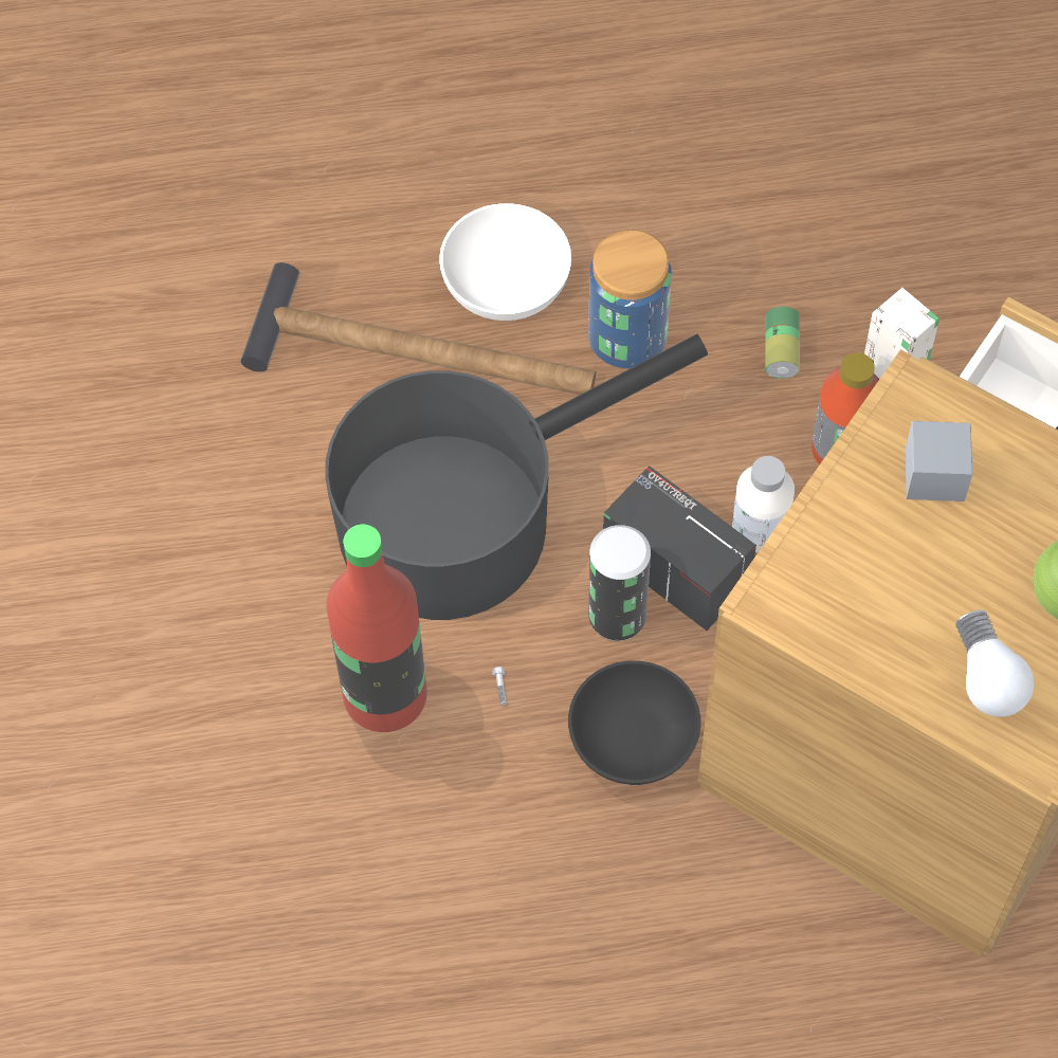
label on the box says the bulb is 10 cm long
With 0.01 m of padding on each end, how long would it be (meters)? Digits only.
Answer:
0.12
